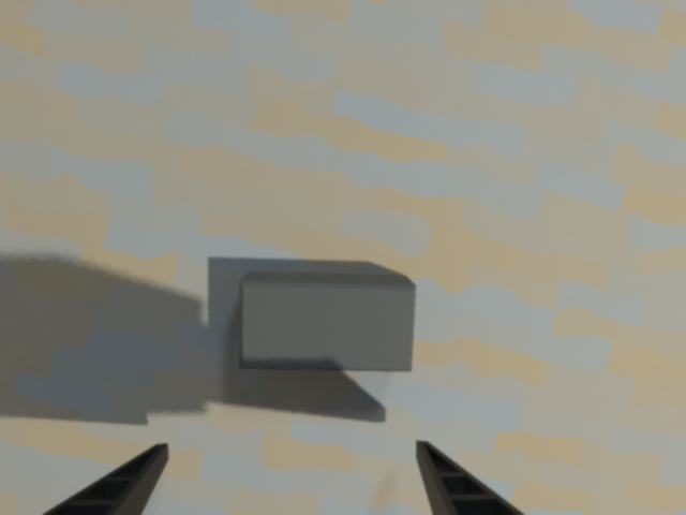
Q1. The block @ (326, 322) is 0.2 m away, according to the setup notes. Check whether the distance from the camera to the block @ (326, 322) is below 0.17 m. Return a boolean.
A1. false

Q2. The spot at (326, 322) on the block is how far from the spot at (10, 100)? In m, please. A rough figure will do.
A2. Between the spot at (326, 322) on the block and the spot at (10, 100), the distance is 0.16 m.

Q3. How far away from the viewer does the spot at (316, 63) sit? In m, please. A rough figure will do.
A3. The z-distance from the camera to the spot at (316, 63) is 0.21 m.

